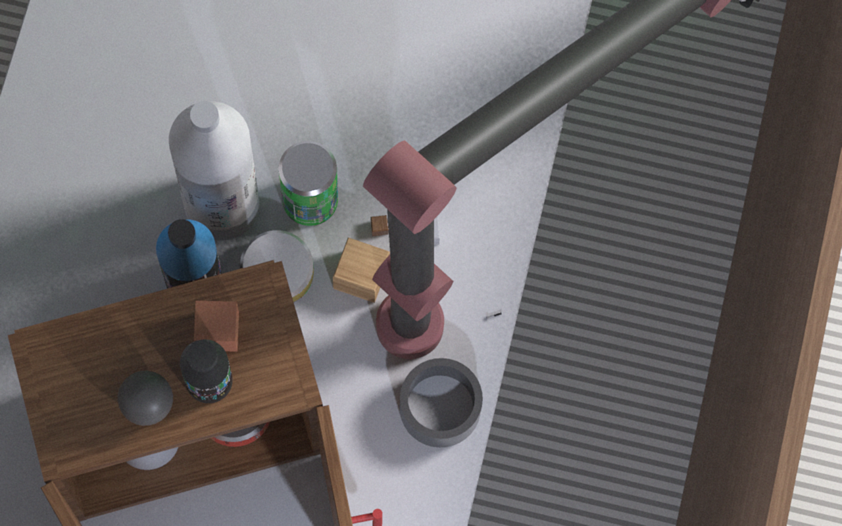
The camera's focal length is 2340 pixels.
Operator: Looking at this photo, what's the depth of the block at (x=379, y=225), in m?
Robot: 2.74 m
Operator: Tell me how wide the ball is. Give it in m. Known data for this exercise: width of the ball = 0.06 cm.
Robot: It looks closer to 0.06 m, so I'd double-check that 0.06 cm.
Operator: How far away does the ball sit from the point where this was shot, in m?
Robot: 2.38 m
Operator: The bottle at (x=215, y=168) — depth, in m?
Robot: 2.52 m
